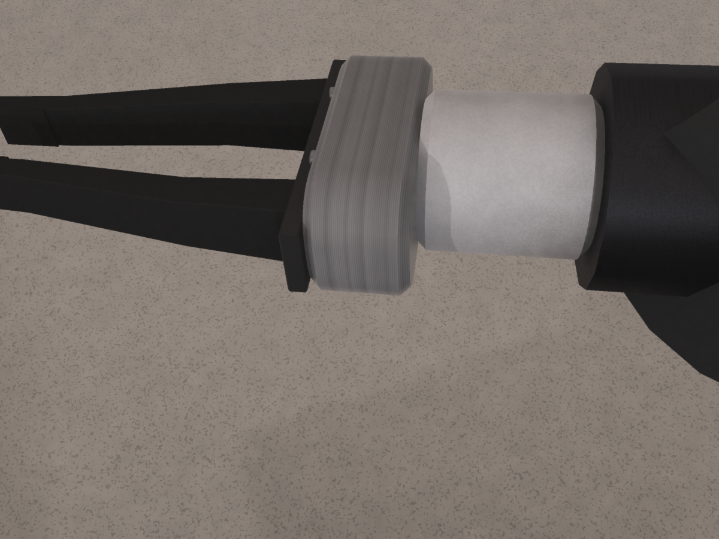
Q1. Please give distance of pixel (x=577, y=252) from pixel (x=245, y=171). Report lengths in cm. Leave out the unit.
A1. 167.1

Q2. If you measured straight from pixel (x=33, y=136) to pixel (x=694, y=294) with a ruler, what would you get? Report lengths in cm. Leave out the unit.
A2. 23.3

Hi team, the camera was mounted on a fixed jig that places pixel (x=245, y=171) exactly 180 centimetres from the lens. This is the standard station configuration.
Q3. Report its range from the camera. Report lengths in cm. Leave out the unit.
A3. 180

